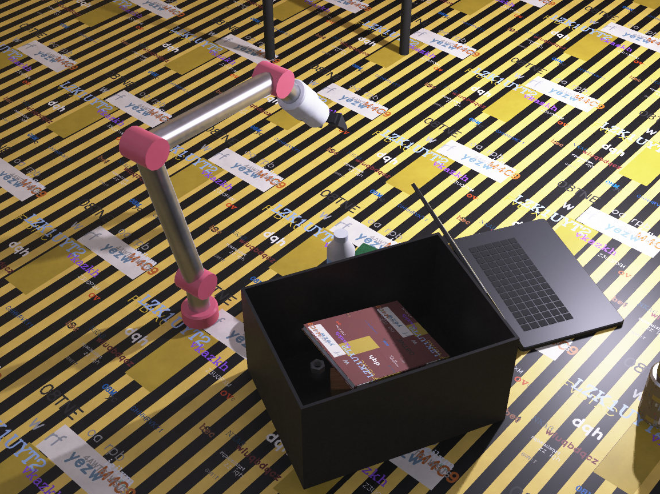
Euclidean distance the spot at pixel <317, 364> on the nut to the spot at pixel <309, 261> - 0.31 meters.
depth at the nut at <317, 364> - 1.92 meters.
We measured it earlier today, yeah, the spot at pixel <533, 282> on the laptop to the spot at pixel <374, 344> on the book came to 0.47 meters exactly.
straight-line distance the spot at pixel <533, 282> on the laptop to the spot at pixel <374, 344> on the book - 0.47 meters.
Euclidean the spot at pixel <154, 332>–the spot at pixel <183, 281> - 0.14 meters.
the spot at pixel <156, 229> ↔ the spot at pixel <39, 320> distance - 0.35 meters.
